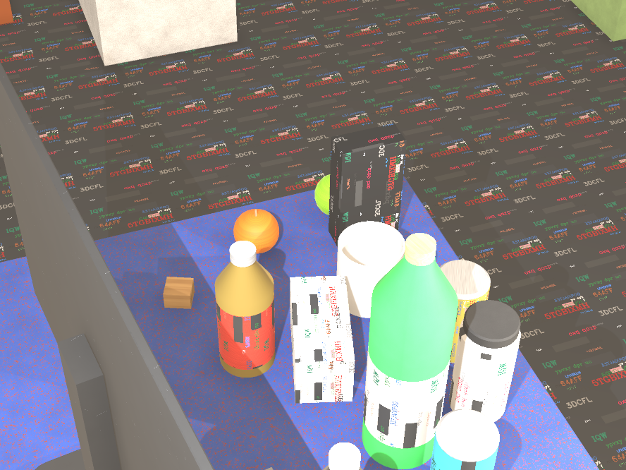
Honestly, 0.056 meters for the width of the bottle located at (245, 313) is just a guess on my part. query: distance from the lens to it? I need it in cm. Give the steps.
Physical size ≈ 6.6 cm
Edge pixels: (217, 309), (274, 308)
Size in pixels = √((274 - 217)² + (309 - 308)²) = 57 px
Focal length ≈ 1080 px
Depth = focal length · physical size / size in pixels = 1080 · 6.6 / 57 = 125.1 cm
